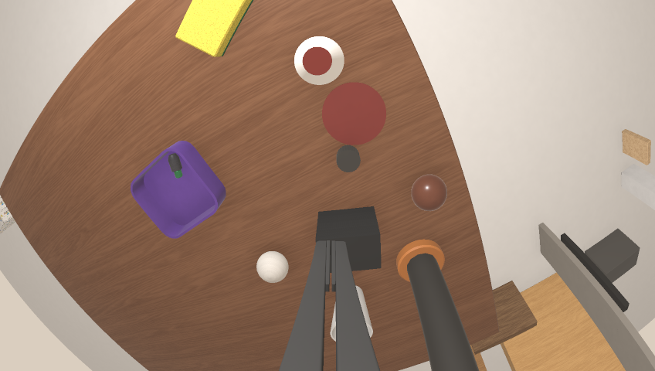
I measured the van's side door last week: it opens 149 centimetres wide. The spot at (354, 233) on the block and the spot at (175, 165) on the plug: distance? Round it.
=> The spot at (354, 233) on the block and the spot at (175, 165) on the plug are 30 centimetres apart.
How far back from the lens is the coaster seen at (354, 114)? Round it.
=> The coaster seen at (354, 114) has a depth from the camera of 42 centimetres.
